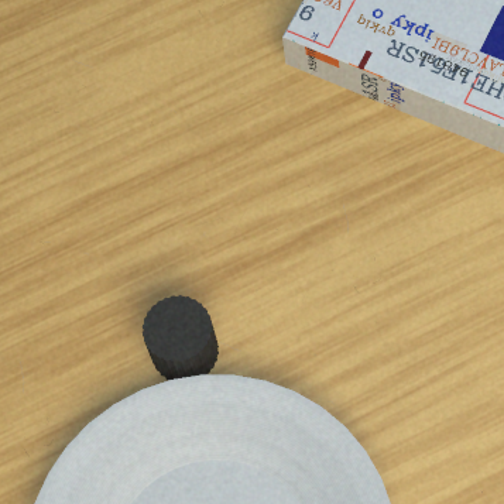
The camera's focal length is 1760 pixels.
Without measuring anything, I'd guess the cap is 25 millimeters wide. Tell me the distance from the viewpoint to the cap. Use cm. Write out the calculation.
Physical span: about 3.1 cm
Edge pixels: (147, 345), (214, 329)
Apparent span = sqrt((214 - 147)^2 + (345 - 329)^2) = 69 px
Depth = focal length * physical span / apparent span = 1760 * 3.1 / 69 = 79.1 cm
